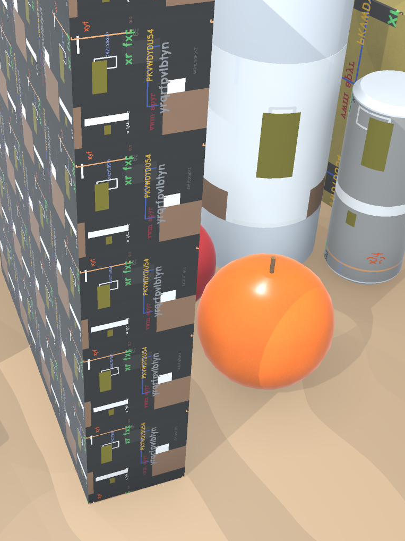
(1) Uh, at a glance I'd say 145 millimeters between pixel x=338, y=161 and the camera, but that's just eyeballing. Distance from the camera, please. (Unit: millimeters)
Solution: About 664 millimeters.
